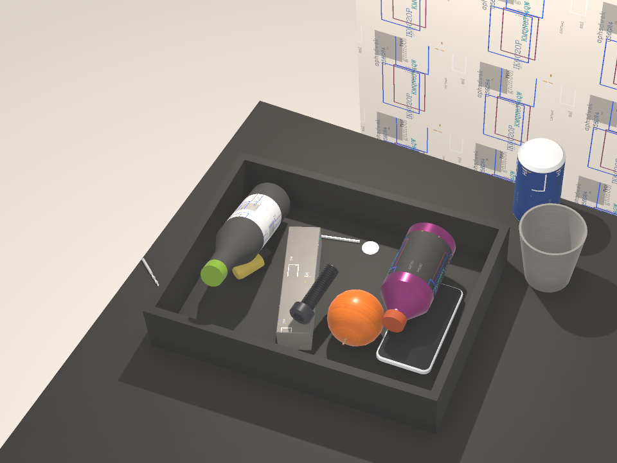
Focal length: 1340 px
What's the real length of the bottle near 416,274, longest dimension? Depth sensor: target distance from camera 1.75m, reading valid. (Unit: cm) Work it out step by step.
Depth ≈ 175.0 cm, as given
Edges: (389, 330), (439, 226)
Apparent size = √((439 − 389)² + (330 − 226)²) = 115 px
True size = depth × apparent size / focal length = 175.0 × 115 / 1340 = 15.0 cm
